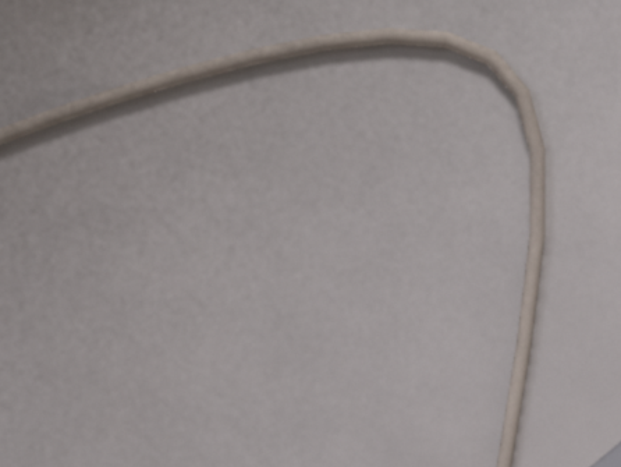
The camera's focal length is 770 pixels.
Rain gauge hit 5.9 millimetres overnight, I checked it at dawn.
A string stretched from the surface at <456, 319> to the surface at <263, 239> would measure 58 millimetres.
